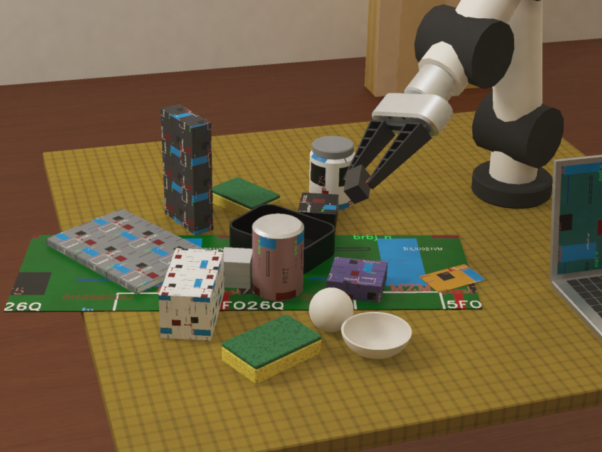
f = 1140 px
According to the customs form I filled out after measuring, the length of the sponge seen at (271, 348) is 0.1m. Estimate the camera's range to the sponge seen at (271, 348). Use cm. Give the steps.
Physical size: about 10.0 cm (from the question)
Endpoints: (231, 366), (312, 330)
Apparent size = sqrt((312 - 231)^2 + (366 - 330)^2) = 89 px
Distance = focal length * physical size / apparent size = 1140 * 10.0 / 89 = 128.1 cm
